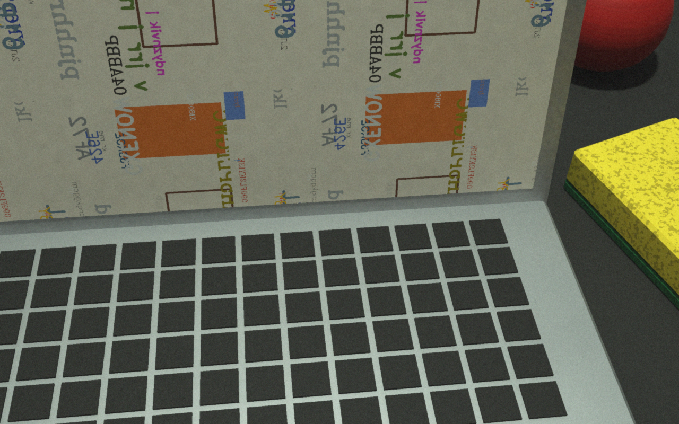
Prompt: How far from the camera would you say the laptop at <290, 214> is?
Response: 0.399 metres

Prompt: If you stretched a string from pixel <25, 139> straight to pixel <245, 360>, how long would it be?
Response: 0.141 metres

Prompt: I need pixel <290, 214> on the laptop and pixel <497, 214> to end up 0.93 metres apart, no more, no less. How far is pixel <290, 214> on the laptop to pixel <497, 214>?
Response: 0.105 metres

